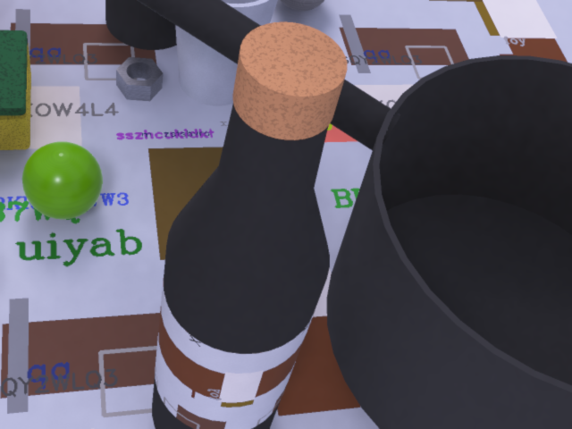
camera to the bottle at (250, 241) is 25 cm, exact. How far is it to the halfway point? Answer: 12.5 cm
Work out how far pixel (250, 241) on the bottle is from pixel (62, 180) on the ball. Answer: 19.2 cm
